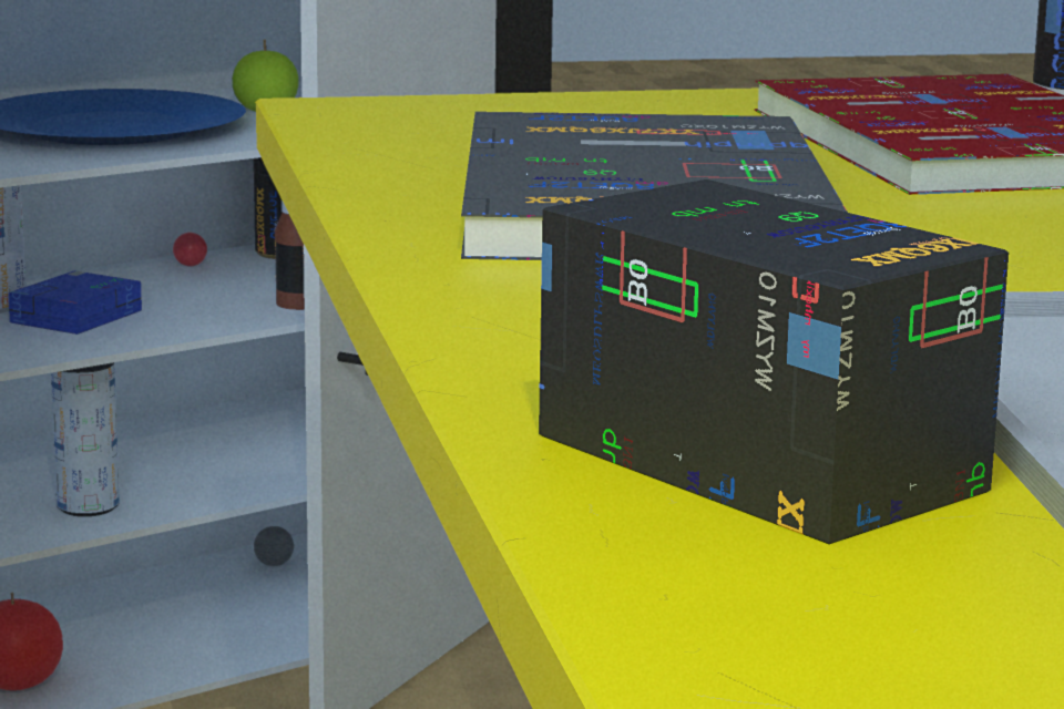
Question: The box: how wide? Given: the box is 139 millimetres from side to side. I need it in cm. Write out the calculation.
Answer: Physical size ≈ 13.9 cm (from the question)
No estimate is needed, so the answer is 13.9 cm.
